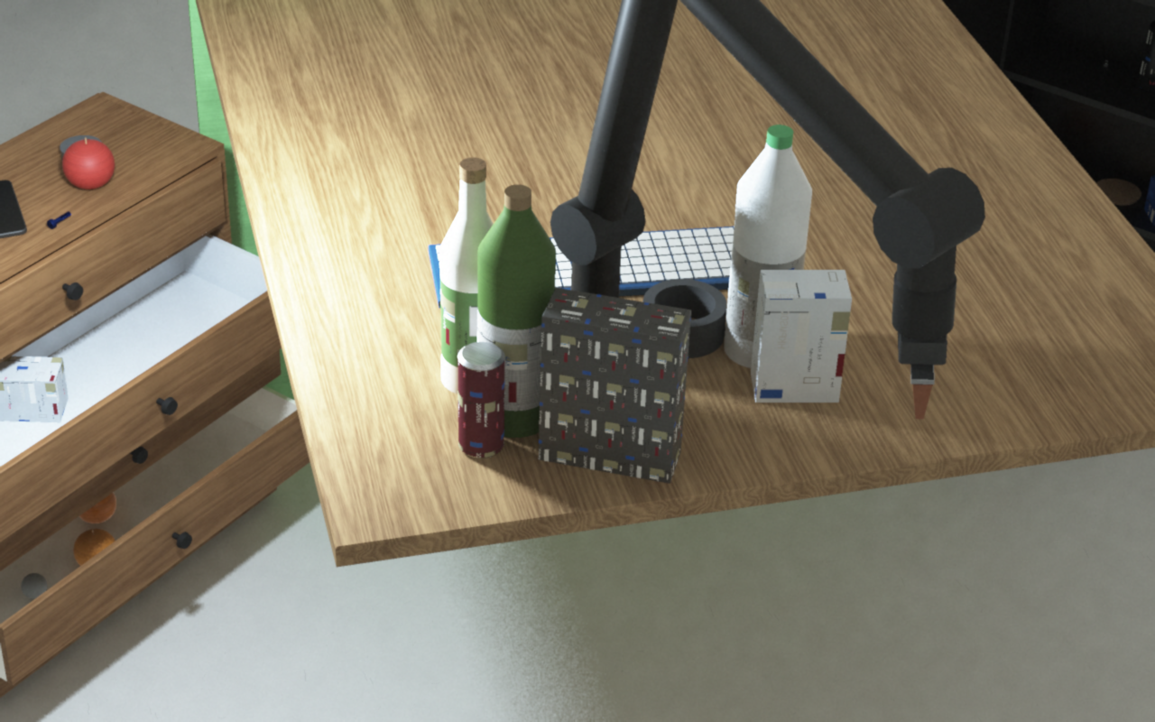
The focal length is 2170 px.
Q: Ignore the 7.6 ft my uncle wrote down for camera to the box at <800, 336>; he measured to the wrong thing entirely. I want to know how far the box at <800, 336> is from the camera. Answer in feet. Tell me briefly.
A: About 8.4 ft from the camera.
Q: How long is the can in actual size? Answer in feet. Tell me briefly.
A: I make the can about 0.5 ft.
